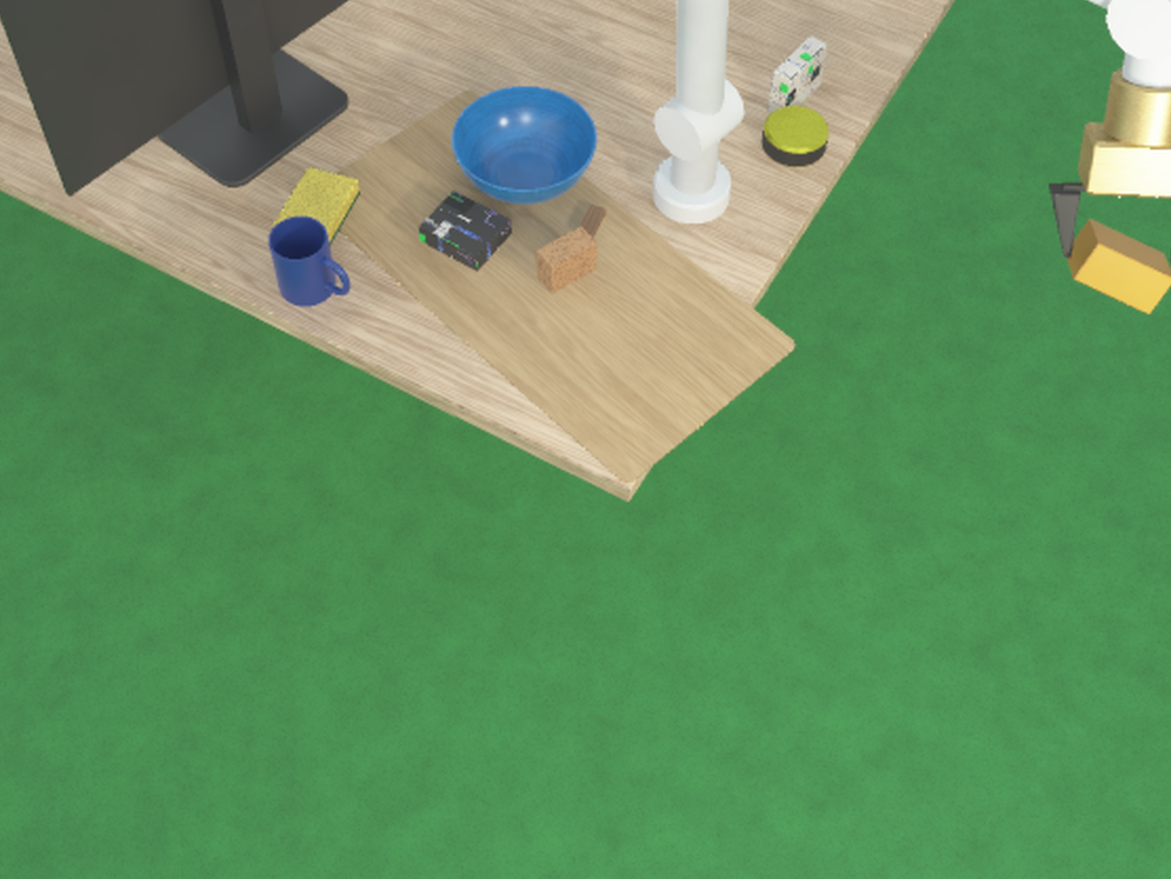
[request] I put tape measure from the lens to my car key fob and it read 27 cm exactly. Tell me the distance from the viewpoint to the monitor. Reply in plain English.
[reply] Its depth is about 189 cm.
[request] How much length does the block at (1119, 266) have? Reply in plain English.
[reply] 10 cm or so.
